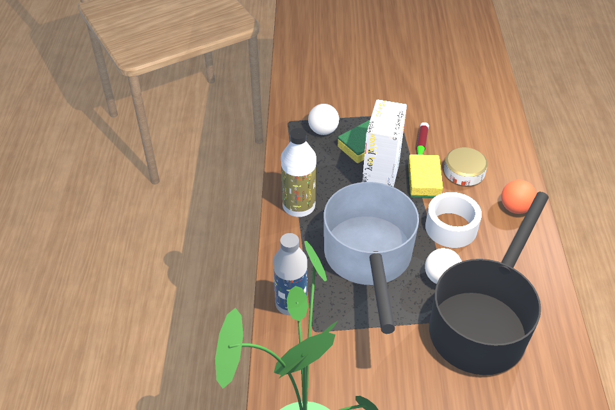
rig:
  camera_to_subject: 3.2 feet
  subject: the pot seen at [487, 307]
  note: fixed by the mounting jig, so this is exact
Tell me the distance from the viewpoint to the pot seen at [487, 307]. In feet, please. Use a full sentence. The pot seen at [487, 307] sits 3.2 feet from the camera.
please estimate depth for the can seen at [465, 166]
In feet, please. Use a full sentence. Relative to the camera, the can seen at [465, 166] sits at a depth of 3.7 feet.
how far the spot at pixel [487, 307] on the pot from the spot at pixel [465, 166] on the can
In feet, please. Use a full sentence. In the real scene, the spot at pixel [487, 307] on the pot and the spot at pixel [465, 166] on the can are separated by 0.8 feet, point to point.
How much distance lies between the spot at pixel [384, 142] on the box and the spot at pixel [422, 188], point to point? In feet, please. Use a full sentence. The spot at pixel [384, 142] on the box and the spot at pixel [422, 188] are 0.4 feet apart.
